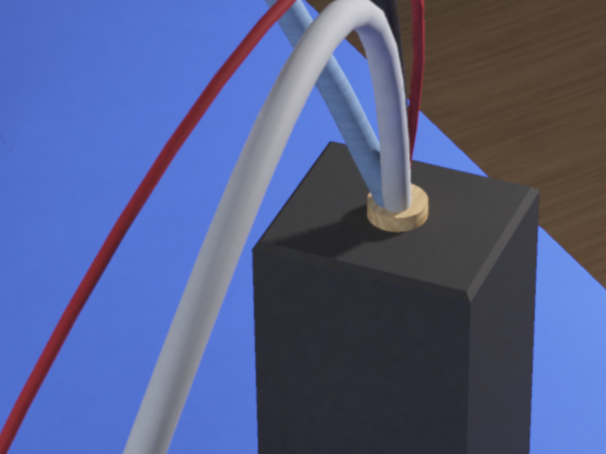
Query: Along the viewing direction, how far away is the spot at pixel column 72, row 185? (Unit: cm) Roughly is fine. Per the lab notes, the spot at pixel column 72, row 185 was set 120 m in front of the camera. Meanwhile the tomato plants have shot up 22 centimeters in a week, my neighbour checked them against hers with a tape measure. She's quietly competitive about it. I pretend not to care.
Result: About 119 centimeters, going by the photo. Is 120 m a typo?
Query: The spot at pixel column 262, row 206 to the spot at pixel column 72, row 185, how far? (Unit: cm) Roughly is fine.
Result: About 7 centimeters
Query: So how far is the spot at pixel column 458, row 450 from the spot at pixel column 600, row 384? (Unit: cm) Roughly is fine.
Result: About 17 centimeters
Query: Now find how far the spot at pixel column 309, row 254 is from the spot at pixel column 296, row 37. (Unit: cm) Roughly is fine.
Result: About 7 centimeters
